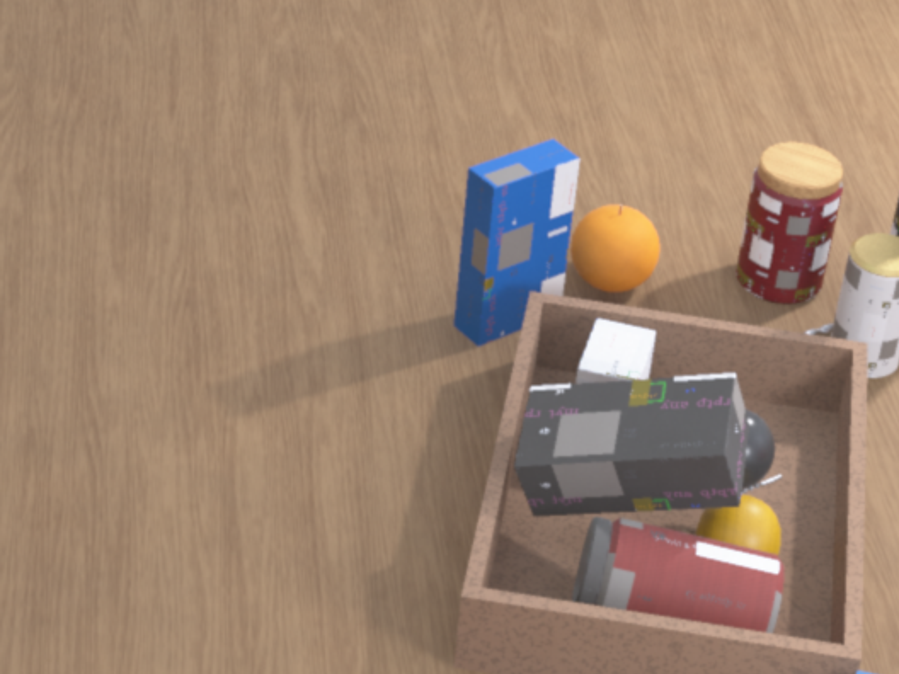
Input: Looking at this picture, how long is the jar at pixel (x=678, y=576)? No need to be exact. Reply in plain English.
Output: Along its longest axis, the jar at pixel (x=678, y=576) measures 15 cm.
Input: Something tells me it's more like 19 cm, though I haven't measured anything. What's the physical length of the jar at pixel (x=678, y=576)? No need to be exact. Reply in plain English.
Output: The overall length of the jar at pixel (x=678, y=576) works out to 15 cm.
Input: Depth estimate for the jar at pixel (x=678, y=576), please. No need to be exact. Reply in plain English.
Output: Along the camera's viewing axis, the jar at pixel (x=678, y=576) is 172 cm out.
